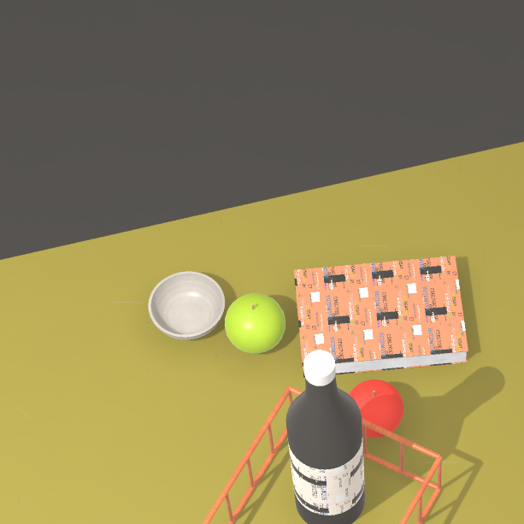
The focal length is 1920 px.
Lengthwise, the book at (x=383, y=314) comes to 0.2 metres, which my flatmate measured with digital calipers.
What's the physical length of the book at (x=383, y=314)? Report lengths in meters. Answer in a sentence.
It's 0.2 metres long.
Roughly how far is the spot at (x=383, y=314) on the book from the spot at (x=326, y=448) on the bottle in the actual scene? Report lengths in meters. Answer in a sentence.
It comes to 0.33 metres.
